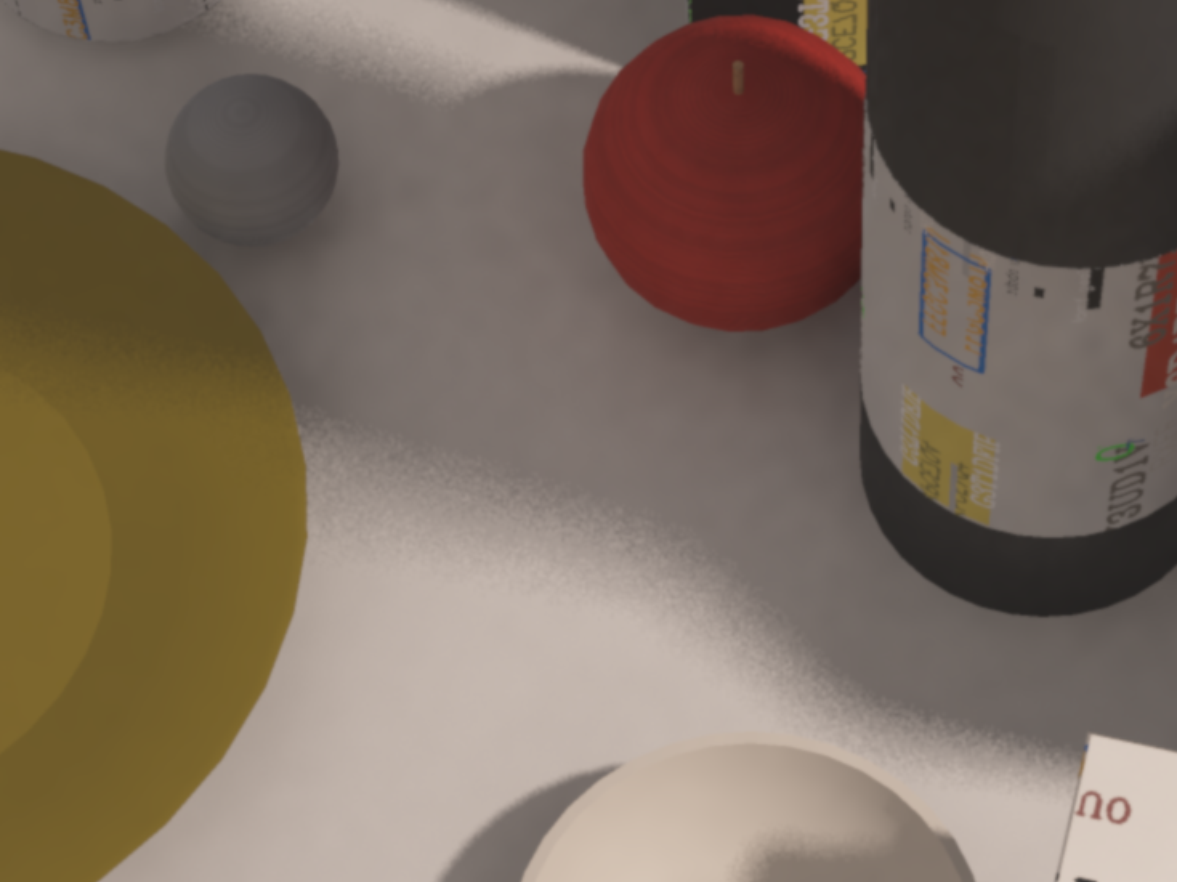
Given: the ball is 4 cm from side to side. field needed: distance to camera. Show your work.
Actual size ≈ 4.0 cm (given)
Opposite edges: (168, 143), (336, 177)
Size in the image = sqrt((336 - 168)^2 + (177 - 143)^2) = 171 px
Focal length ≈ 3980 px
Distance = focal length * actual size / size in the image = 3980 * 4.0 / 171 = 93.1 cm
